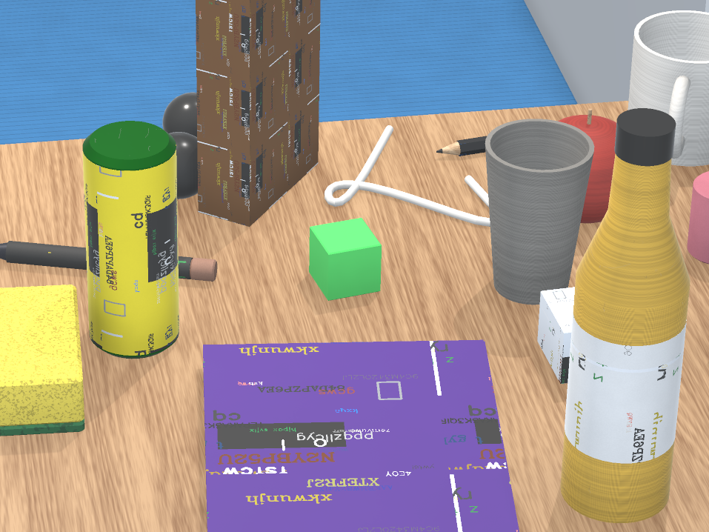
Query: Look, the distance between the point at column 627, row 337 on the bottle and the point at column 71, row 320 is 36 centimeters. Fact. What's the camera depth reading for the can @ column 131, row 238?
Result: About 166 centimeters.
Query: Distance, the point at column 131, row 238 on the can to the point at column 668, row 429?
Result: About 34 centimeters.
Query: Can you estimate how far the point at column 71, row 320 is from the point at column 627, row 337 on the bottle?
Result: 36 centimeters.
